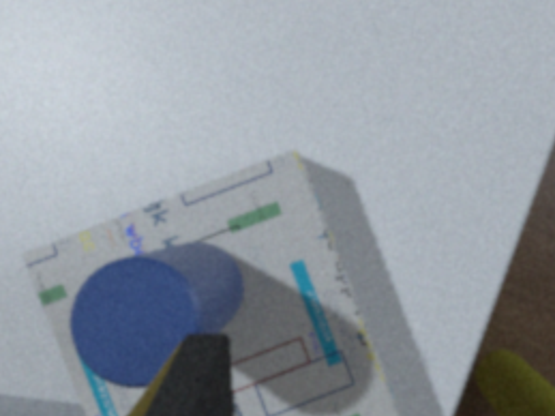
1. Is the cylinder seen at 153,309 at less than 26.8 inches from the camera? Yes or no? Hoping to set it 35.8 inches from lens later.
Yes
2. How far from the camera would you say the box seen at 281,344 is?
It's about 10.3 inches away.
